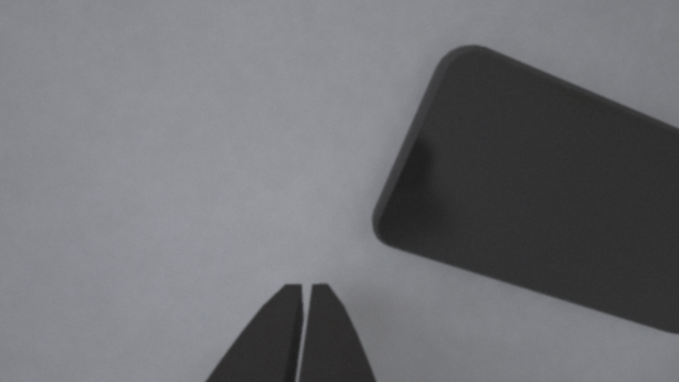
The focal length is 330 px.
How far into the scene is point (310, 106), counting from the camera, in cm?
11.7 centimetres
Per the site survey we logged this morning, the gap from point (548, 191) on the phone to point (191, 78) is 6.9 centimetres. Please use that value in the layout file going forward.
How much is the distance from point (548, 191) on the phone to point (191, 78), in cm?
6.9 centimetres
